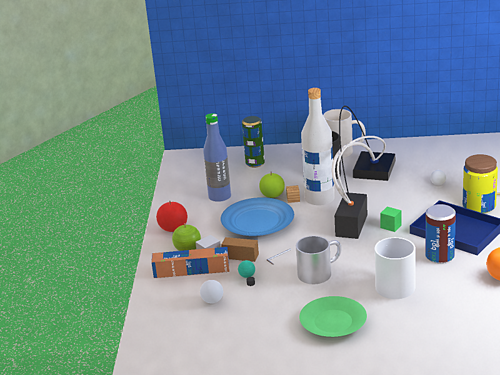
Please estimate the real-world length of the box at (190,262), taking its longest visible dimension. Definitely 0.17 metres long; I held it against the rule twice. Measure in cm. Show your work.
Actual size ≈ 17.0 cm (as stated)
Answer: 17.0 cm
